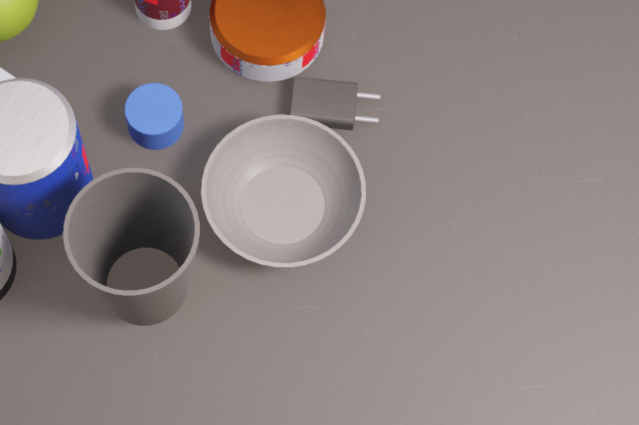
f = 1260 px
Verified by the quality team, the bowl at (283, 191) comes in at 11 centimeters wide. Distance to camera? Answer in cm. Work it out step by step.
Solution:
True size ≈ 11.0 cm (from the question)
Opposite edges: (202, 191), (365, 191)
Size in the image = 365 − 202 = 163 px
Distance from the camera = focal length × true size / size in the image = 1260 × 11.0 / 163 = 85.0 cm
